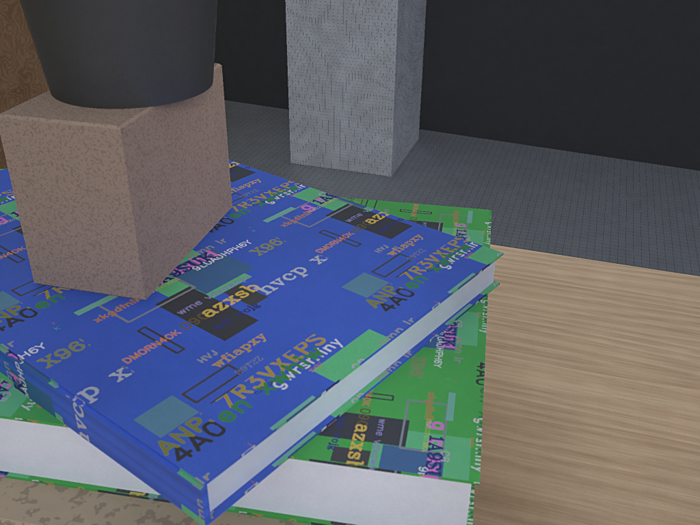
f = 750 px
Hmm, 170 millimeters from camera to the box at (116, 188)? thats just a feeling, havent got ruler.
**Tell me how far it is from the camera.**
About 226 millimeters

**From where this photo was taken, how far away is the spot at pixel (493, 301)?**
About 469 millimeters

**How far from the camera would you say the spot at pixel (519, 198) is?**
About 2796 millimeters

